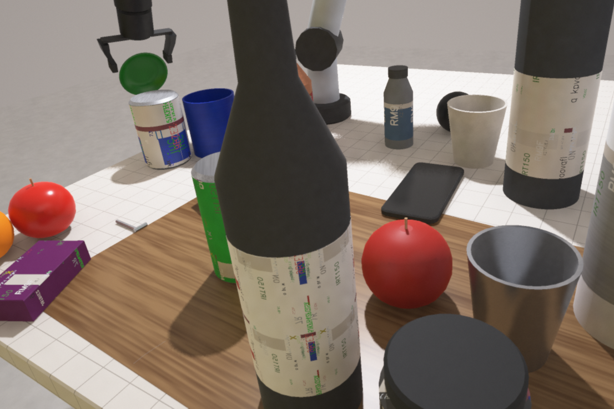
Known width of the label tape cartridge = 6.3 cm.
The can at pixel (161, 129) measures 7.2 cm across.
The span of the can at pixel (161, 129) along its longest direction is 12.1 cm.
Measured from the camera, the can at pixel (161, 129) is 71.8 cm away.
